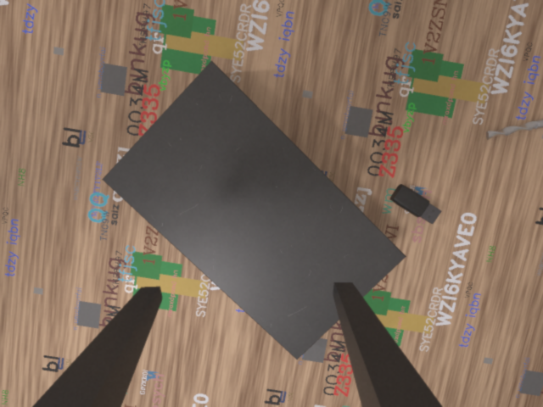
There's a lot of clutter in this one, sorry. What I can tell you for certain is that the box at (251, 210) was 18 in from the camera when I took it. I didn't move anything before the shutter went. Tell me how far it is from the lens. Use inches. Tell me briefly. 18 in.
